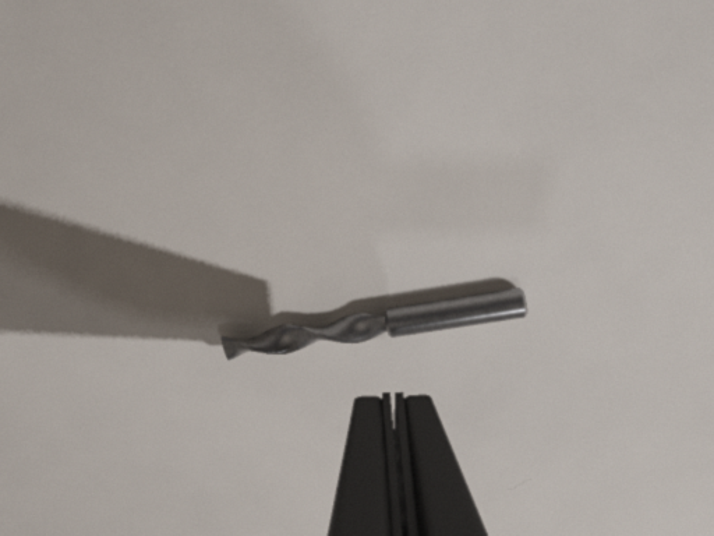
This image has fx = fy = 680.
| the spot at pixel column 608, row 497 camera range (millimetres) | 195 |
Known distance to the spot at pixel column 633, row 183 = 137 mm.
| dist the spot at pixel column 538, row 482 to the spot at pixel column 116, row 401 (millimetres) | 119 |
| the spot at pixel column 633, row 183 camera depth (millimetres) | 137 |
